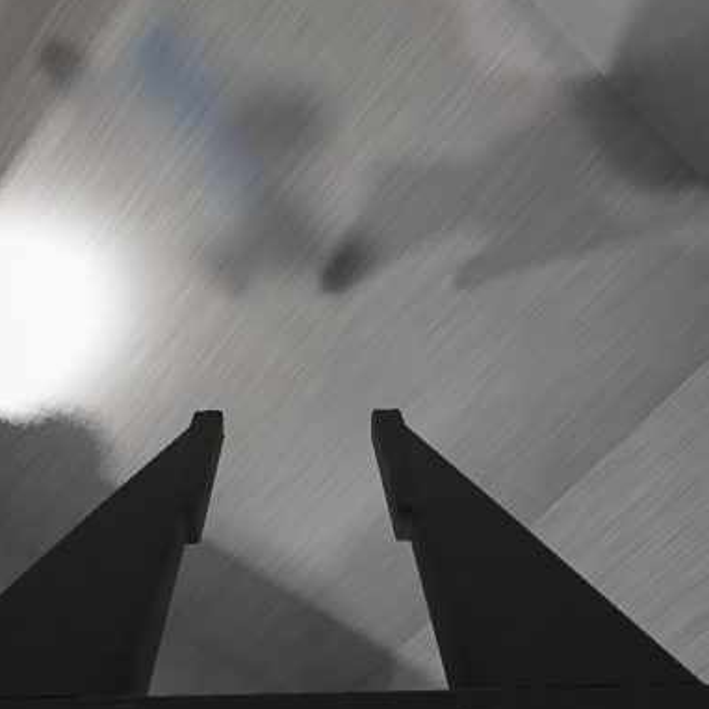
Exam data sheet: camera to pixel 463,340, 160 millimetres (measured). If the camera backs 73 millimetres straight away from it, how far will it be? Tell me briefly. Going by the figure you gave, it's 233 millimetres.
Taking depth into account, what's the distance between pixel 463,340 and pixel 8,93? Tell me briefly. The 3D distance between pixel 463,340 and pixel 8,93 comes to 135 millimetres.
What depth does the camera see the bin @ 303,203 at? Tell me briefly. The depth of the bin @ 303,203 is 138 millimetres.
